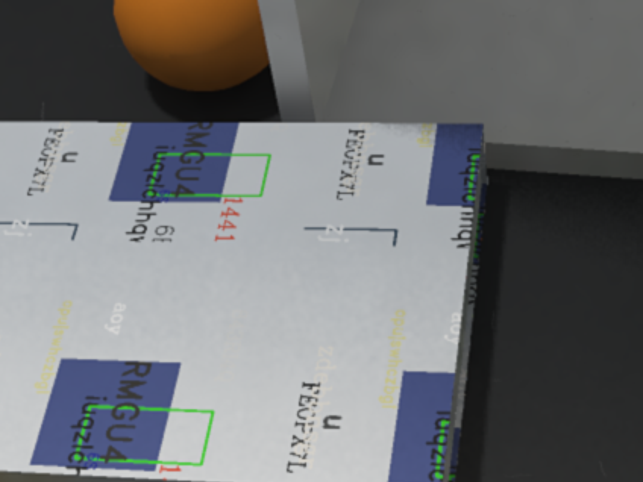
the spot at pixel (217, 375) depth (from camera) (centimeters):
53.2
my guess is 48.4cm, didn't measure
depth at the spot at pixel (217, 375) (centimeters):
53.2
